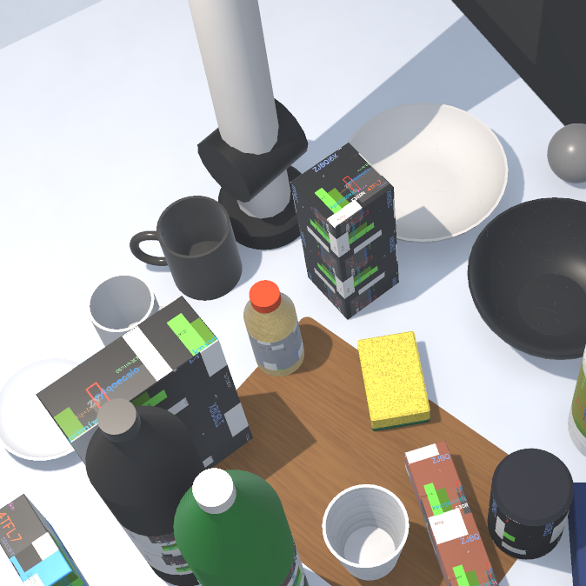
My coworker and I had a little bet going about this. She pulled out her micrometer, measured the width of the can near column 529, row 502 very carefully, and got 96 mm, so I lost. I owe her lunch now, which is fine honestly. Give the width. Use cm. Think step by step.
Actual size = 9.6 cm (your figure)
There's nothing to calculate: the width is 9.6 cm.
